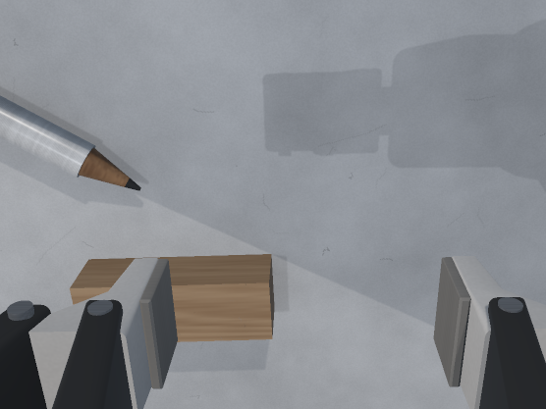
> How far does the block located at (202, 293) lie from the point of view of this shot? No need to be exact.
27 cm
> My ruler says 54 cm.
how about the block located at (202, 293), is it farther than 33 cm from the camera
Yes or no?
Yes
